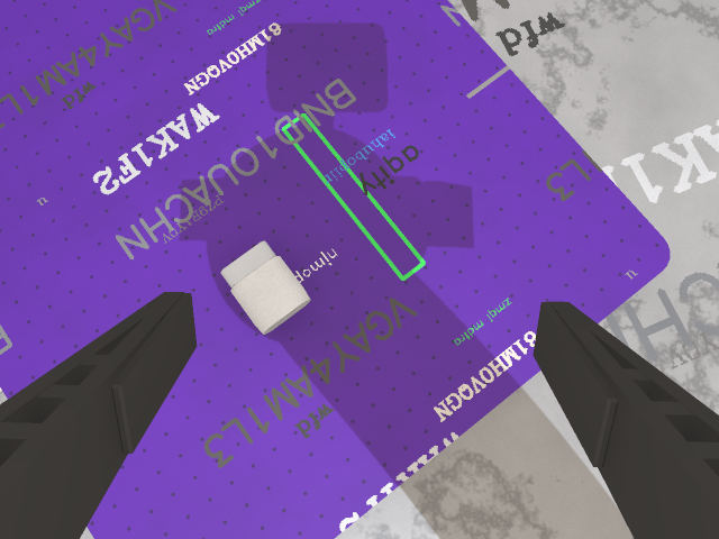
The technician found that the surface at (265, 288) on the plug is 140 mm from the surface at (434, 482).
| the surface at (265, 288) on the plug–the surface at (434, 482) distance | 140 mm. |
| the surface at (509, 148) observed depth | 327 mm. |
